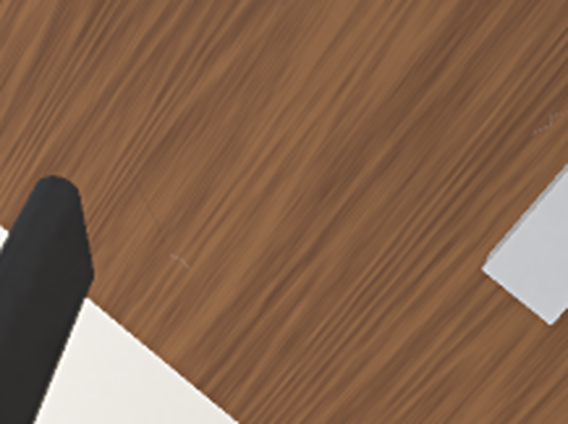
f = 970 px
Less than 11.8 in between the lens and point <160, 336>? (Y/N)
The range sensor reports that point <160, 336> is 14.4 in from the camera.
N
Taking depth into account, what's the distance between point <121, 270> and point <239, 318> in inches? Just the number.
1.9
